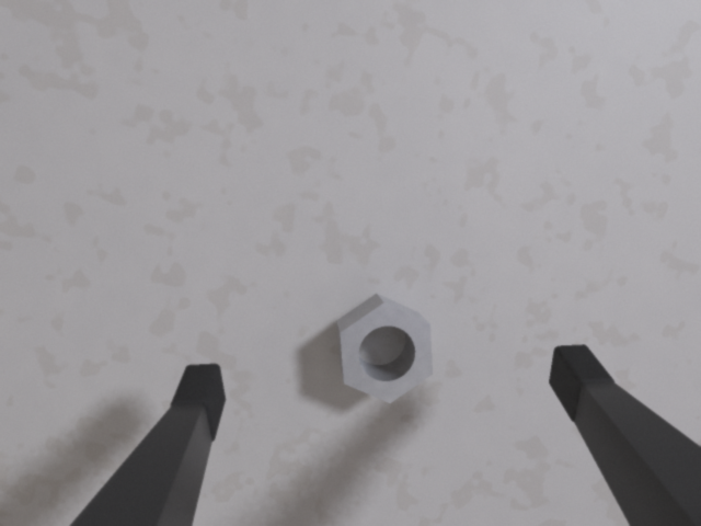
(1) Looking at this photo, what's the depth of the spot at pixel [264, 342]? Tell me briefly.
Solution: Roughly 15.6 centimeters.
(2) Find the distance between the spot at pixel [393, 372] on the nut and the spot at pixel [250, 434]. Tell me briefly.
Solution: approx 4.9 centimeters
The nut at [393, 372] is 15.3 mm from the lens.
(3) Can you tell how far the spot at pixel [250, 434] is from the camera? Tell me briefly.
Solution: The depth is 16 centimeters.
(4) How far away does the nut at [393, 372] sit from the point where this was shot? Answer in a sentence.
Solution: I think there's been a mix-up: it looks like 15.3 centimeters, not 15.3 mm.
